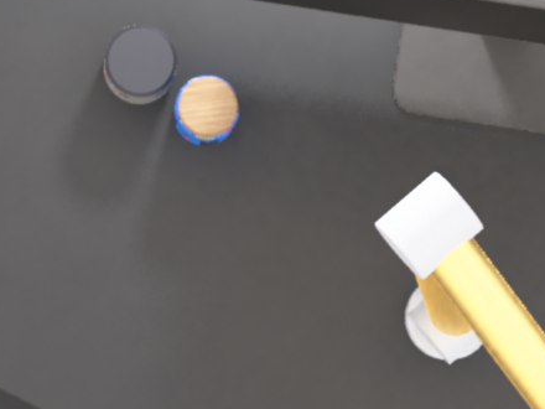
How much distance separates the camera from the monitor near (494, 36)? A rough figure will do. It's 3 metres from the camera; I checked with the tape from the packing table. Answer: 3 metres
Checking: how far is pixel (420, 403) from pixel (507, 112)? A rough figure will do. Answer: ~0.2 metres
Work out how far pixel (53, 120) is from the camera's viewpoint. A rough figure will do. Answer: ~3.1 metres
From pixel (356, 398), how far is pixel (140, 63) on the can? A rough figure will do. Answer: ~0.3 metres
